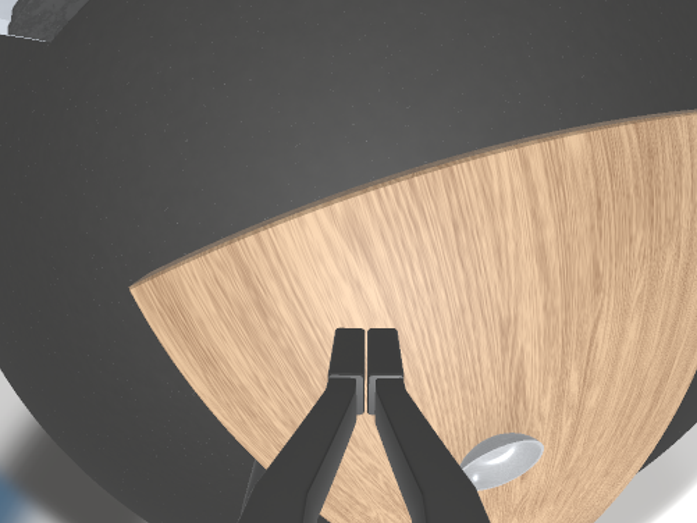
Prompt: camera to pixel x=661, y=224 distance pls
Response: I'd say 13.8cm.

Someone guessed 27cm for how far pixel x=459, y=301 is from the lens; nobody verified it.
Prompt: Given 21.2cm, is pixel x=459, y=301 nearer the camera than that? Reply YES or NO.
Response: YES

